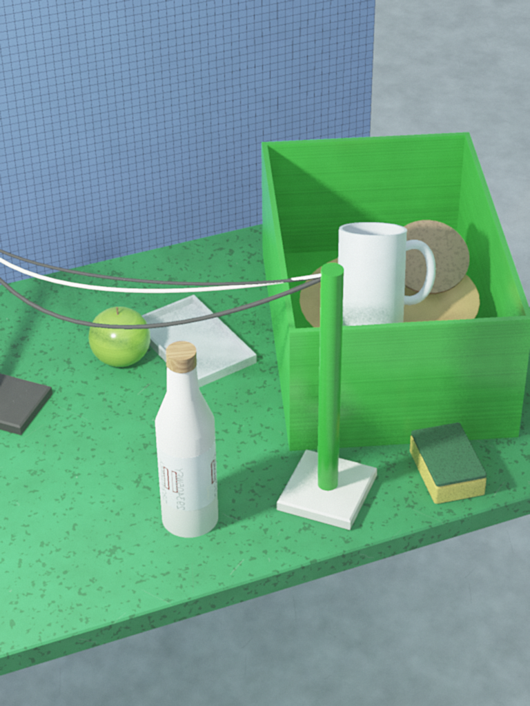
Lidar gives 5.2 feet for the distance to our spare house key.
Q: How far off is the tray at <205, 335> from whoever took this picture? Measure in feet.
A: 6.3
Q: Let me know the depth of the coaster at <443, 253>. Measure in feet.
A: 6.1
